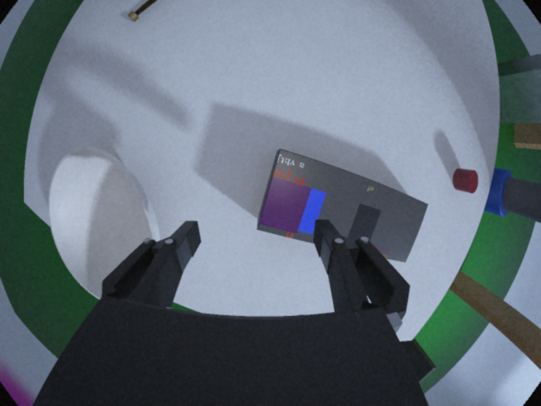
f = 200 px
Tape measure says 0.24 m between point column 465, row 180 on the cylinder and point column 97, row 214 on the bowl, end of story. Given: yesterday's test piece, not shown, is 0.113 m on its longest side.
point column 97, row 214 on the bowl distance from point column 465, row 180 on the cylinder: 0.24 m
